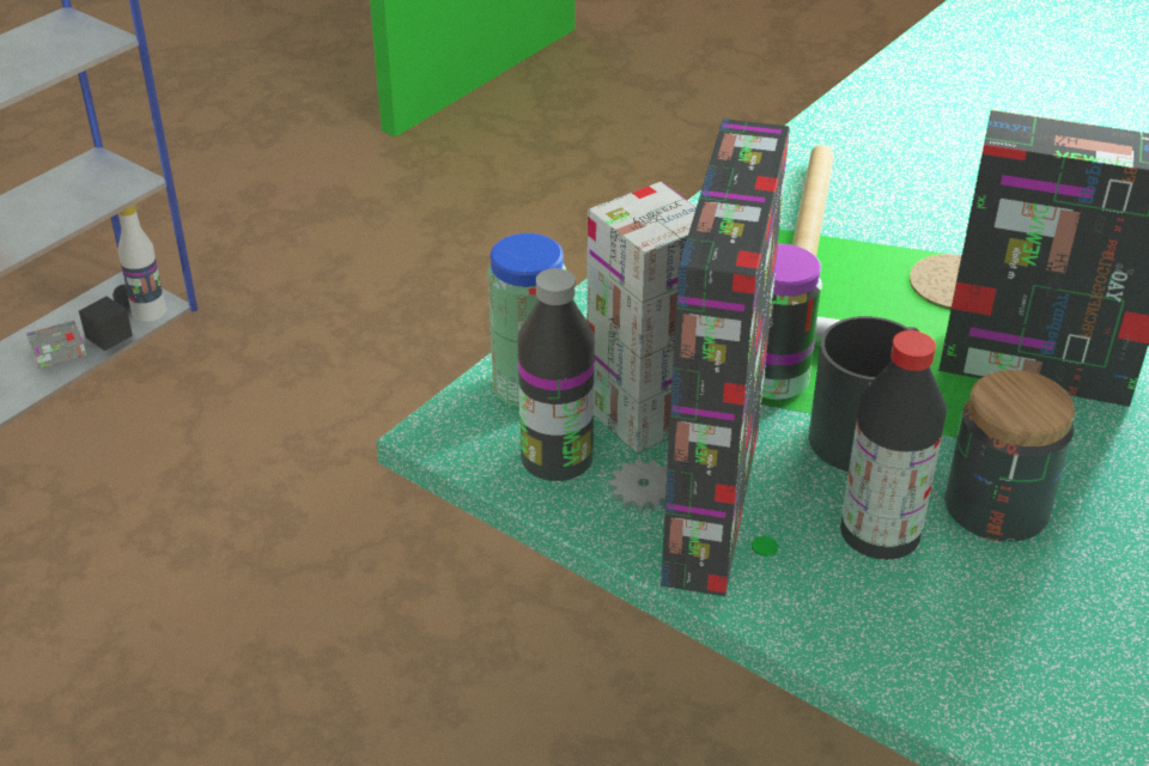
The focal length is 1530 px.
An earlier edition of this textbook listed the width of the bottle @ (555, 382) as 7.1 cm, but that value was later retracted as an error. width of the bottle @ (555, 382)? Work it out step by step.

Depth ≈ 119.8 cm
Opposite edges: (518, 374), (594, 374)
Span in the image = 594 - 518 = 76 px
True span = depth · span in the image / focal length = 119.8 · 76 / 1530 = 6.0 cm
